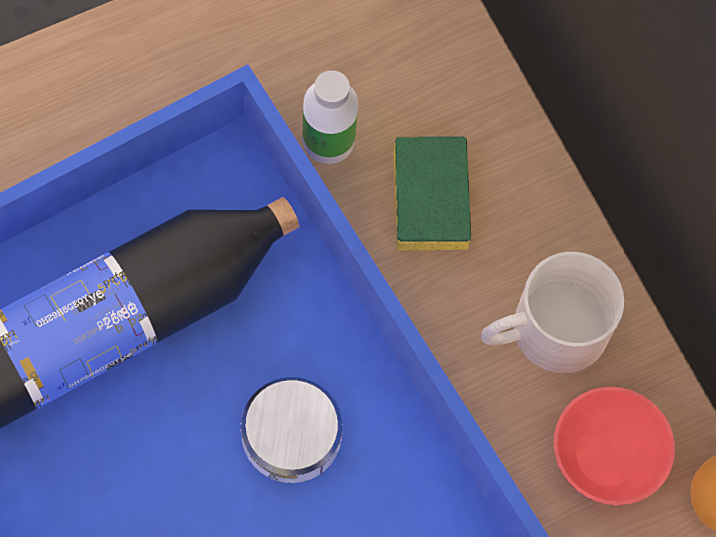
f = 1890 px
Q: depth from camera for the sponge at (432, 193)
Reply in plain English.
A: The depth is 5.5 ft.
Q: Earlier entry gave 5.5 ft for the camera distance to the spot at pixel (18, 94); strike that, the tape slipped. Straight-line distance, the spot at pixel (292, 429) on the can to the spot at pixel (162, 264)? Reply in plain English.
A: Around 0.6 ft, point to point.
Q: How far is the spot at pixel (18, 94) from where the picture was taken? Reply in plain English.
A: It's roughly 5.6 ft from the lens.
